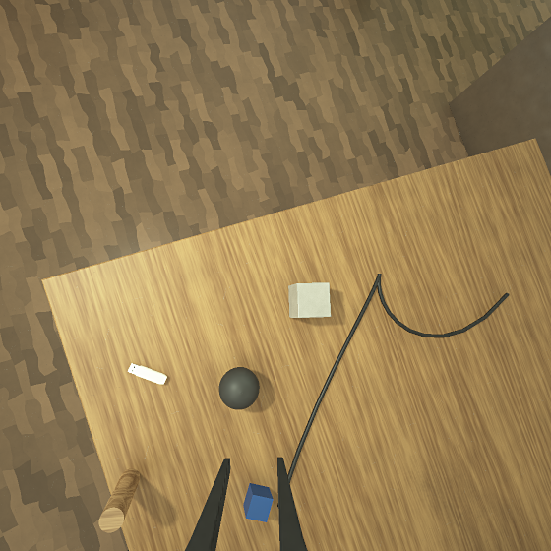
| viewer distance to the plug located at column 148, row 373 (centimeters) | 42.8 |
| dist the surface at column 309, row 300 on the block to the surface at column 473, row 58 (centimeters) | 210.1 |
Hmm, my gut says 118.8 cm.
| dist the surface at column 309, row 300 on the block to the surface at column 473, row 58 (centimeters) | 210.1 |
